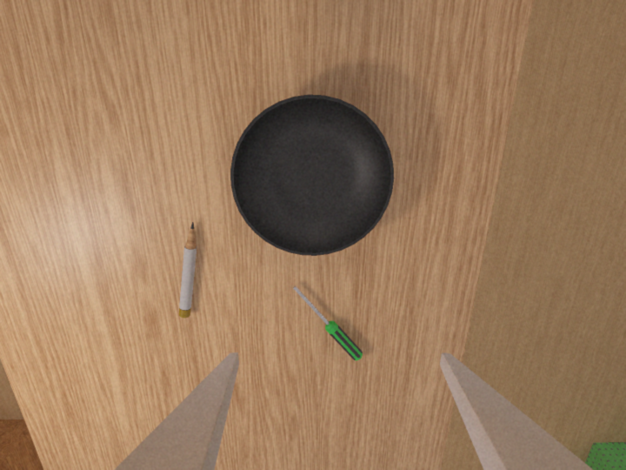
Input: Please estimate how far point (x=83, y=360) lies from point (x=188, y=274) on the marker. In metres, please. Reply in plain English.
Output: Close to 0.201 m.
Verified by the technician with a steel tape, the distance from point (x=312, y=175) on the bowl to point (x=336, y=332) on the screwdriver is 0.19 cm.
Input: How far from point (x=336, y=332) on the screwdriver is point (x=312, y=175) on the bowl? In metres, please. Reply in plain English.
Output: Roughly 0.189 m. The 0.19 cm figure must have the wrong number or unit.
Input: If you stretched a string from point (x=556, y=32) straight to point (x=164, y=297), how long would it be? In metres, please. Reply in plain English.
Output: 1.063 m
